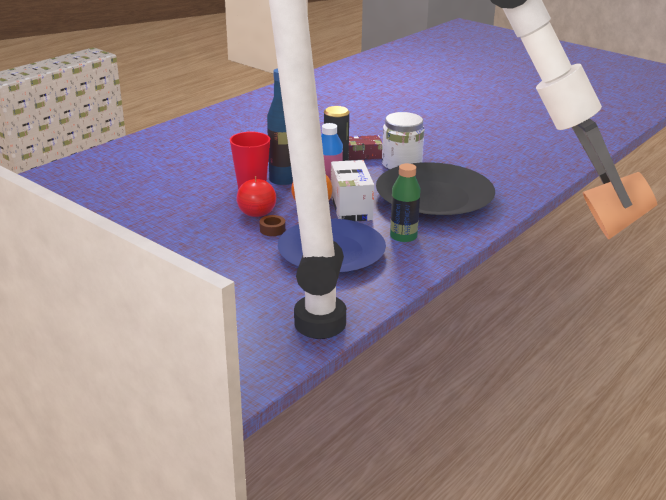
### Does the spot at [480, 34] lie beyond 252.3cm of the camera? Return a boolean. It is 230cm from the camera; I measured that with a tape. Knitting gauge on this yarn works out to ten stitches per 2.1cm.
false

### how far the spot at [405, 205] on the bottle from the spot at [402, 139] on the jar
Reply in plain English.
Taking depth into account, the spot at [405, 205] on the bottle and the spot at [402, 139] on the jar are 24.8cm apart.

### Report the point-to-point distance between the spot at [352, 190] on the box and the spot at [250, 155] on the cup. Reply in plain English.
The segment joining the spot at [352, 190] on the box and the spot at [250, 155] on the cup has a length of 18.7cm.

